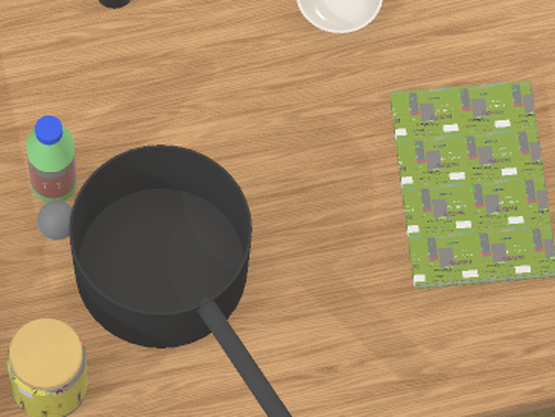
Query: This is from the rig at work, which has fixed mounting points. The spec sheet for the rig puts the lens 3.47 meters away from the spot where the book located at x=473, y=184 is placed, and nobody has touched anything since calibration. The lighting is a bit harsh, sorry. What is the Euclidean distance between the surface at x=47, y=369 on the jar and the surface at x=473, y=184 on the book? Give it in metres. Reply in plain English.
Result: The 3D distance between the surface at x=47, y=369 on the jar and the surface at x=473, y=184 on the book comes to 0.51 meters.
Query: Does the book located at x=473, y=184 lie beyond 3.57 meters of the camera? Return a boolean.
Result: False
